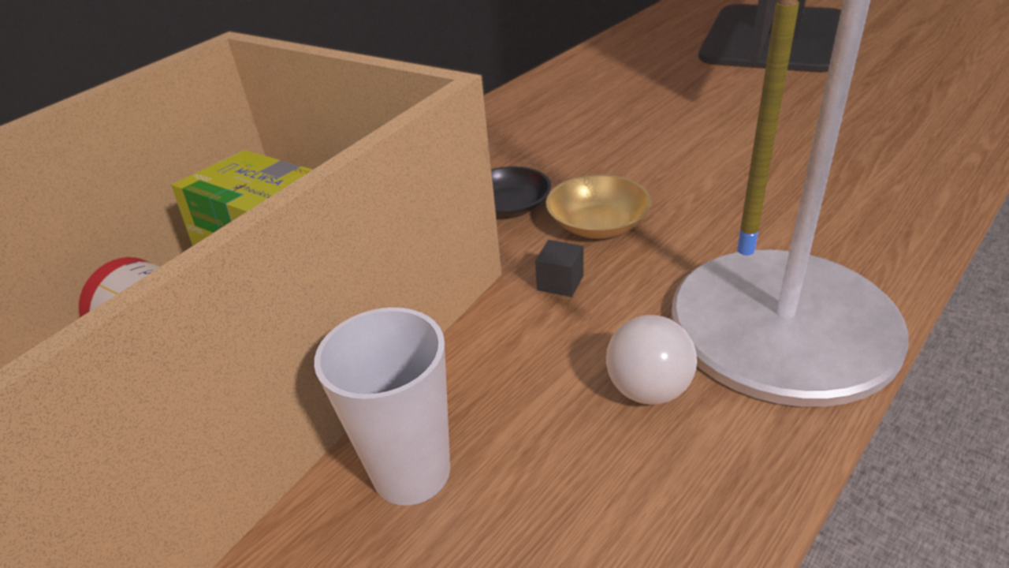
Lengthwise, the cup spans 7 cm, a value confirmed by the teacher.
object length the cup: 7 cm.
